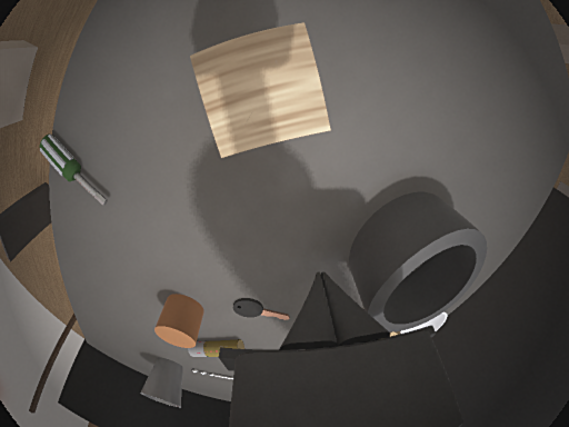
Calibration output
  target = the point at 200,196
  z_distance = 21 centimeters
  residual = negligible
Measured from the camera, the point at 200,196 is 21 centimeters away.
